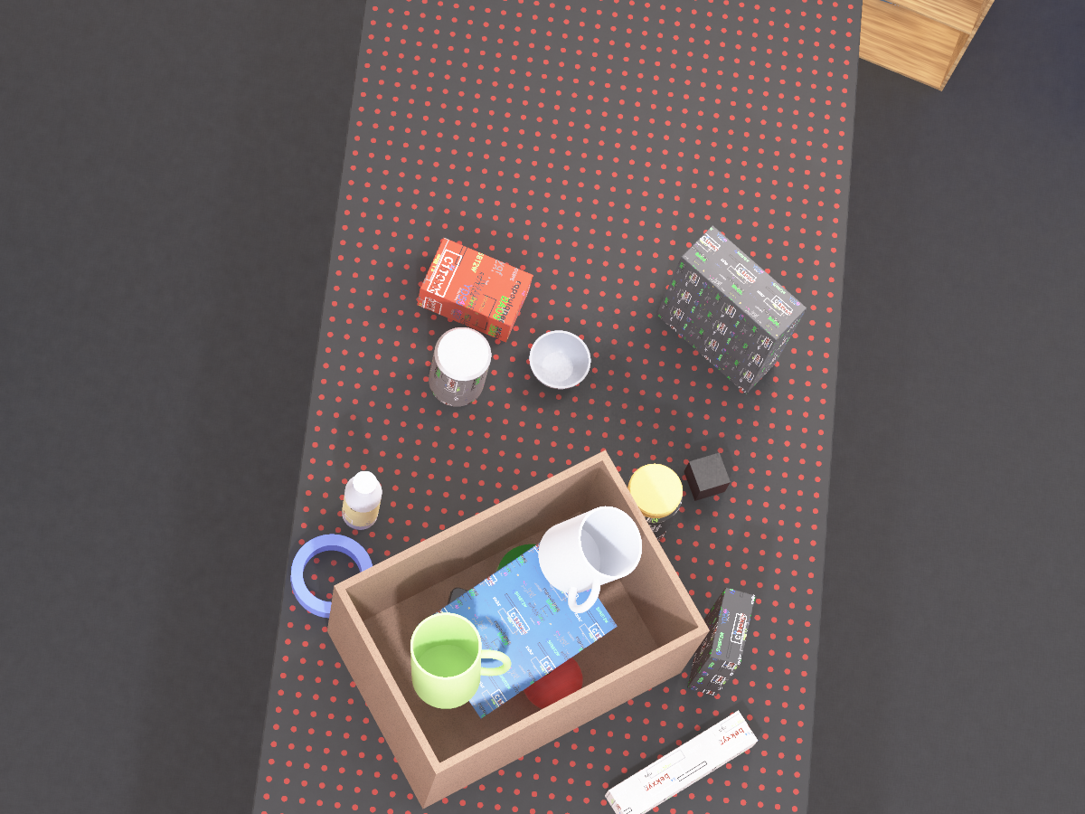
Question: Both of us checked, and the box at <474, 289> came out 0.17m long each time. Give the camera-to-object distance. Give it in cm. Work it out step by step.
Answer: Physical size ≈ 17.0 cm, as given
Edges: (428, 270), (520, 309)
Apparent size = √((520 − 428)² + (309 − 270)²) = 100 px
Focal length ≈ 2670 px
Depth = focal length × physical size / apparent size = 2670 × 17.0 / 100 = 453.9 cm
